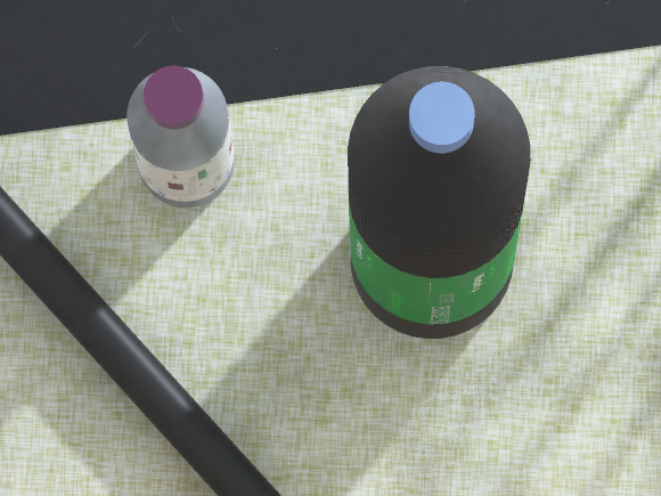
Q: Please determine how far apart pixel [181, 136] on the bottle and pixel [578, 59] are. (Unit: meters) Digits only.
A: 0.25
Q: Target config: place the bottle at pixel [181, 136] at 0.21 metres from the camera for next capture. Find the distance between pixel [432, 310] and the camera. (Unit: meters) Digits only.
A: 1.99
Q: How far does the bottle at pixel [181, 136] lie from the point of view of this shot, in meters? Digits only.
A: 1.97
